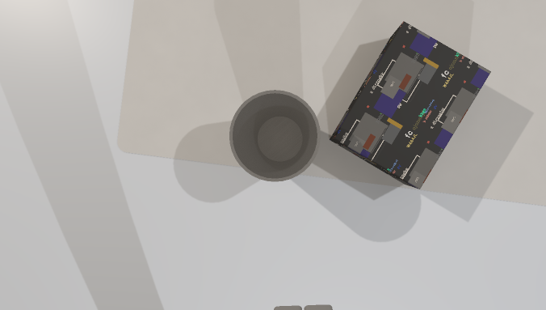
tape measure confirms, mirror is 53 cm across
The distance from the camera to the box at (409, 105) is 39 cm.
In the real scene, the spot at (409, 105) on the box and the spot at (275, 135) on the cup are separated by 15 cm, point to point.
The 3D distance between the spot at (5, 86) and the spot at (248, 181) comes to 32 cm.
